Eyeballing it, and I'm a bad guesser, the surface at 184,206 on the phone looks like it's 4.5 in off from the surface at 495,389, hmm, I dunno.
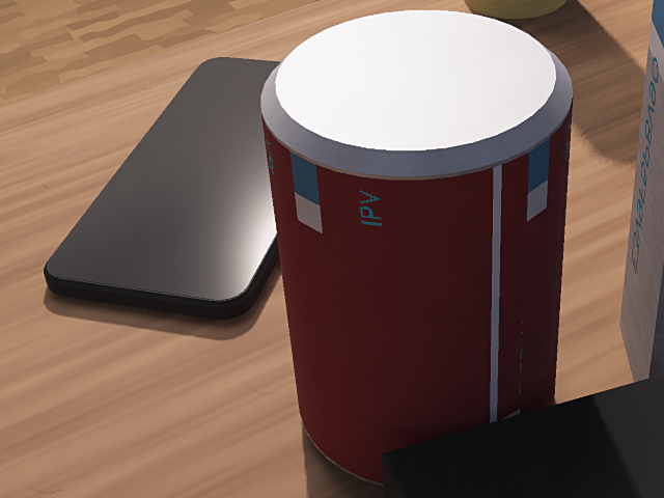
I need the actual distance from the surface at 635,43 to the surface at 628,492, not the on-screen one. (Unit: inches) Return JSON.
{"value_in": 10.9}
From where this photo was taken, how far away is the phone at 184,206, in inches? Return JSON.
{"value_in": 16.4}
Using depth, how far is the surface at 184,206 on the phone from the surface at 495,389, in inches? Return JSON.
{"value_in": 6.4}
